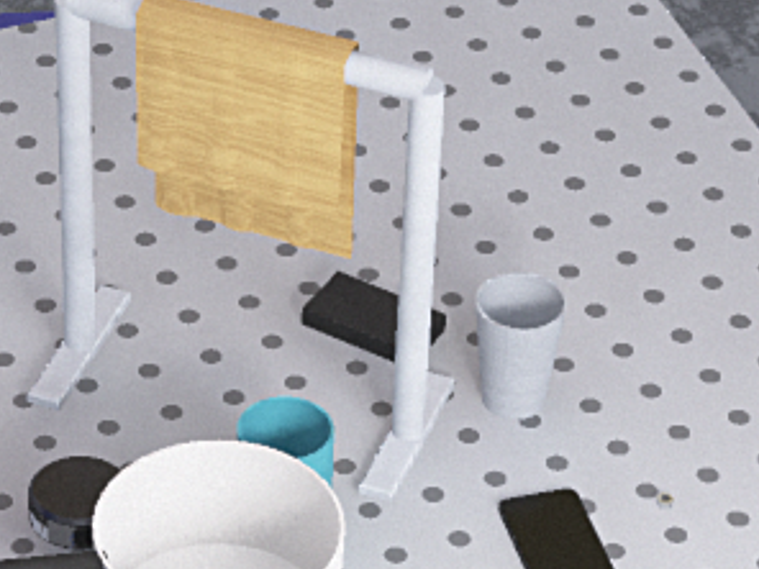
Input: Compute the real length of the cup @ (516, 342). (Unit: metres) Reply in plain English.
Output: About 0.13 m.
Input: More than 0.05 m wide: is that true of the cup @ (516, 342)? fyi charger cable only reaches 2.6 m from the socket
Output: Yep.
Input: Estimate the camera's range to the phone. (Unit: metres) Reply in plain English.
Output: 3.08 m, roughly.
